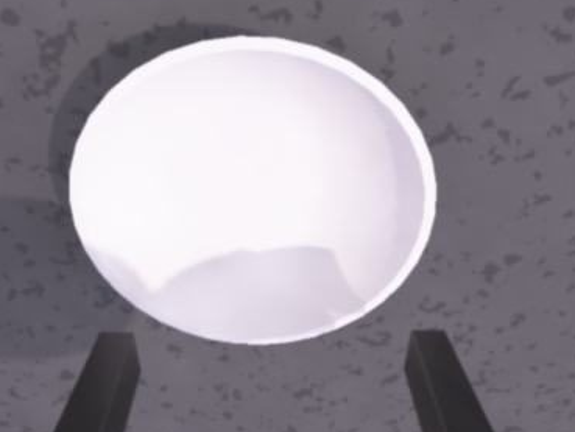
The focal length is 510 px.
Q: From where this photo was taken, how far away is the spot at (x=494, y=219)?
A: About 7.5 inches
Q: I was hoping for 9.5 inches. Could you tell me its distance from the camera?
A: About 7.5 inches
